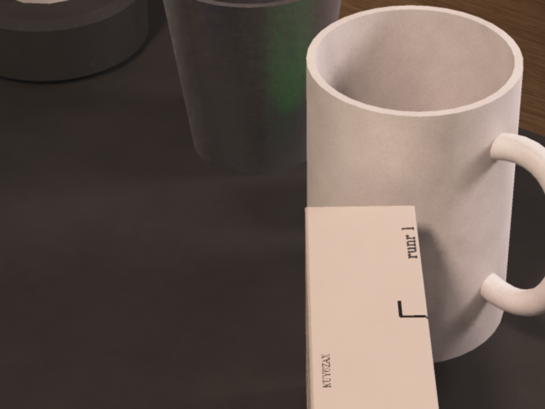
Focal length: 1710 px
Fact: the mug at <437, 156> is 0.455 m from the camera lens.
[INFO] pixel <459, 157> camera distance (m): 0.457
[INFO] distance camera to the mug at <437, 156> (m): 0.455
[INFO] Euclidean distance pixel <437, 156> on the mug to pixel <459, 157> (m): 0.007
